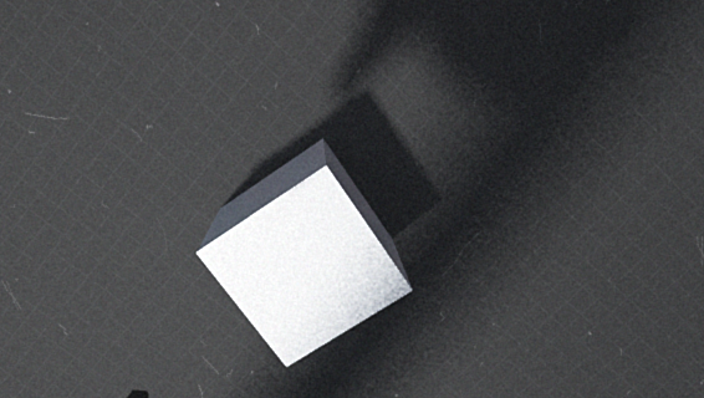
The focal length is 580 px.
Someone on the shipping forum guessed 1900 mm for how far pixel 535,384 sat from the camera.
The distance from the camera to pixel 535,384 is 313 mm.
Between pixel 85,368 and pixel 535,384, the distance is 237 mm.
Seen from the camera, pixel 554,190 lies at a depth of 285 mm.
